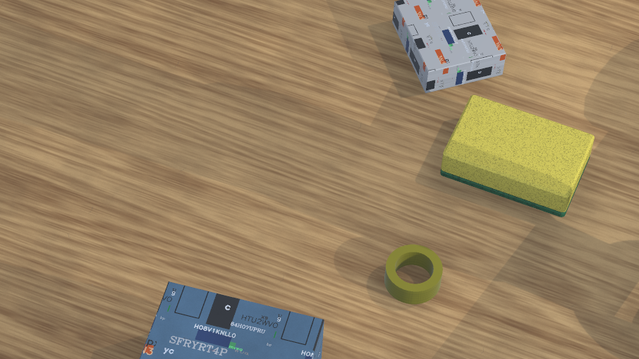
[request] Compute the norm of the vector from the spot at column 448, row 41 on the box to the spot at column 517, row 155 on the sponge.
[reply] 14 cm
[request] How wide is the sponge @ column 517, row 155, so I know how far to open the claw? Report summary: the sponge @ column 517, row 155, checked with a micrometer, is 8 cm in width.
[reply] 8 cm
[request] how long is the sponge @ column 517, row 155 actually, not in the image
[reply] 12 cm
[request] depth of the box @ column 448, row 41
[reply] 176 cm
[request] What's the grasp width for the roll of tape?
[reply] 5 cm
